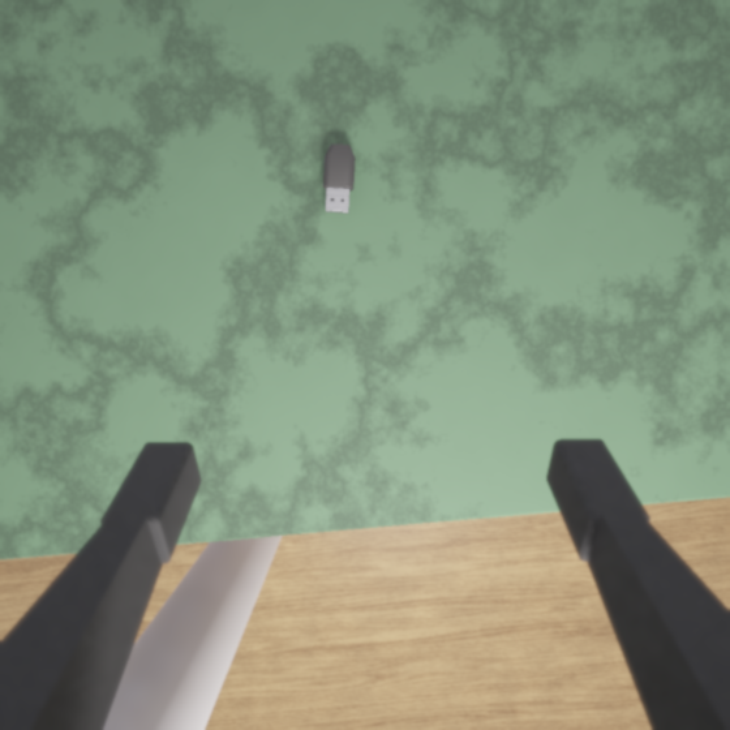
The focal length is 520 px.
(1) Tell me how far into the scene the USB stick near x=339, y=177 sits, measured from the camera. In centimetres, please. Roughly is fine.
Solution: around 27cm
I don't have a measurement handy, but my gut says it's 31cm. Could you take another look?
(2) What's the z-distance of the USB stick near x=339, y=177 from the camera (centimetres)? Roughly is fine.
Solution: around 27cm
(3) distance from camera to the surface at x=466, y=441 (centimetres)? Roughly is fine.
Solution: around 29cm
